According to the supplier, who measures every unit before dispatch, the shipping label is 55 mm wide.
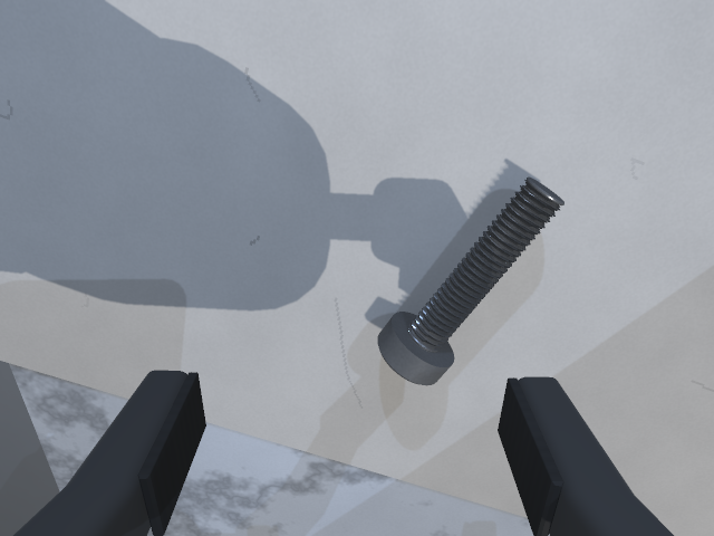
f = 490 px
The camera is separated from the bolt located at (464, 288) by 112 mm.
